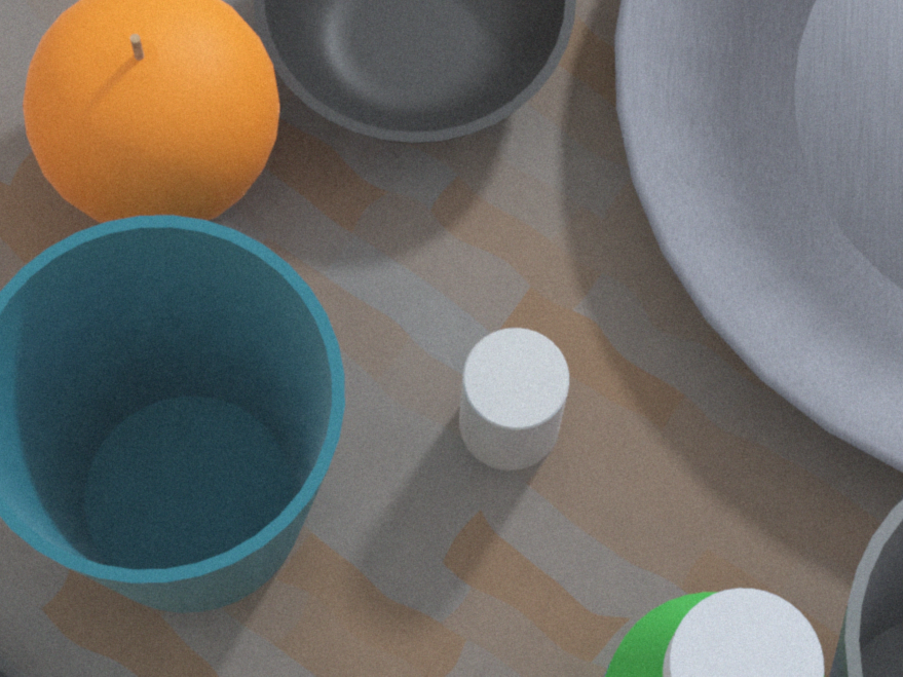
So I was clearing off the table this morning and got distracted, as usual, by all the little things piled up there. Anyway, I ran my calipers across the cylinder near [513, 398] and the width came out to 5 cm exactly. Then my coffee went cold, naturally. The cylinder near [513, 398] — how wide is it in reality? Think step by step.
True size = 5.0 cm (as stated)
Answer: 5.0 cm
